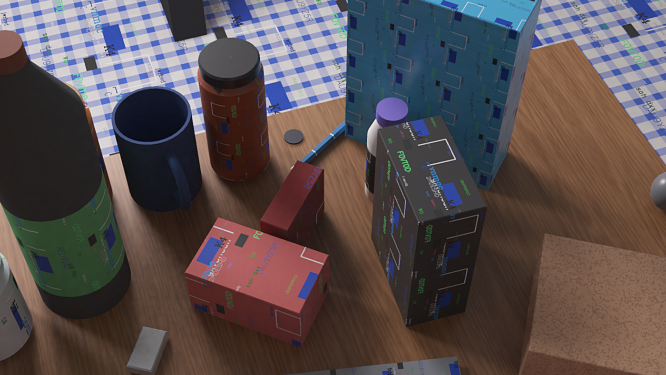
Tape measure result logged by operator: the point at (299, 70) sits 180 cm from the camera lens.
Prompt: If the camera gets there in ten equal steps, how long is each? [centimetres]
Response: 18 cm

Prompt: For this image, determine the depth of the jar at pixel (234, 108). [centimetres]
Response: 70 cm

